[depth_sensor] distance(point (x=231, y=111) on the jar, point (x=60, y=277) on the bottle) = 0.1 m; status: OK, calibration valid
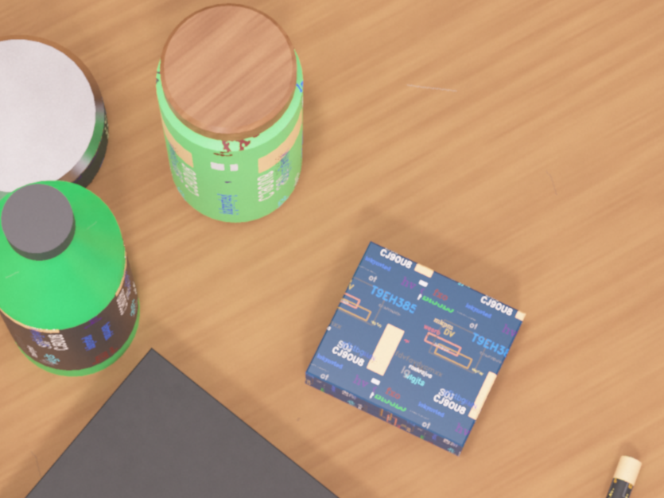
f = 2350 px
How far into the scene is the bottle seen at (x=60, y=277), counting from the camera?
0.969 m

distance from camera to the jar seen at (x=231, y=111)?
0.987 m

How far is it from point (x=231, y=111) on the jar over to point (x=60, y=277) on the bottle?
0.1 m

